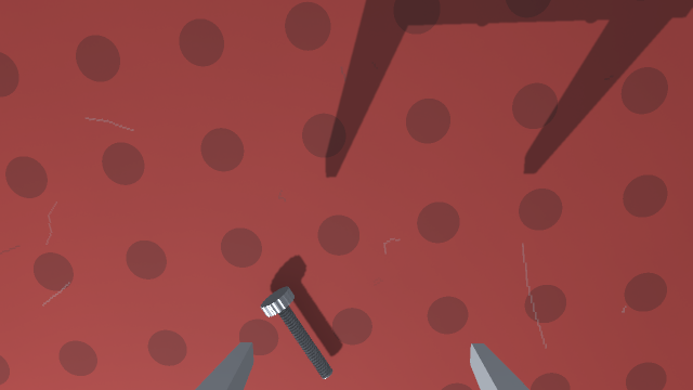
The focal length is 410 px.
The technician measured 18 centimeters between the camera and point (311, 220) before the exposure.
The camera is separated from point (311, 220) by 18 centimeters.
